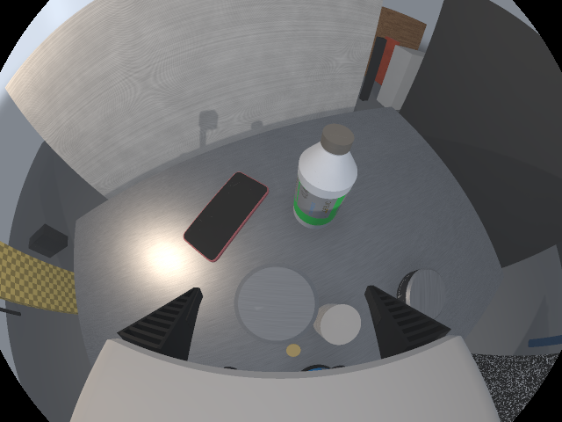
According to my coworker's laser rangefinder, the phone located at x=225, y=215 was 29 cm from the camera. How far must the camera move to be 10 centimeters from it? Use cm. 19 centimeters
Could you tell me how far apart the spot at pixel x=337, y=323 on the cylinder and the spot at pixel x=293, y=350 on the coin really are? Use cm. 8.1 centimeters
